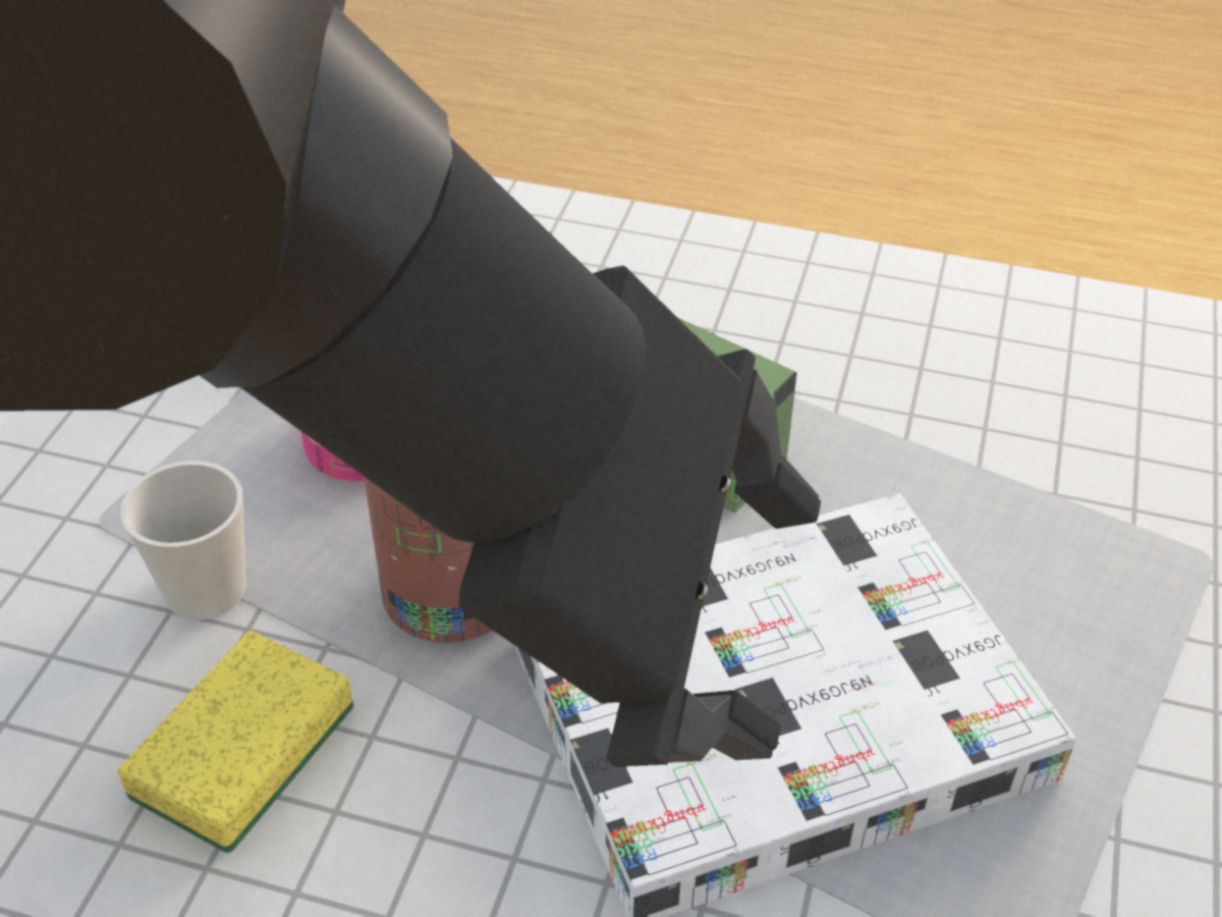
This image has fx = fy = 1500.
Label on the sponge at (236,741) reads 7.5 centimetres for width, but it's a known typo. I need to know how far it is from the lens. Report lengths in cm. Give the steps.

Actual span ~ 7.8 cm
Edge pixels: (187, 695), (290, 782)
Span in pixels = sqrt((290 - 187)**2 + (782 - 695)**2) = 135 px
Distance = focal length * actual span / span in pixels = 1500 * 7.8 / 135 = 86.7 cm
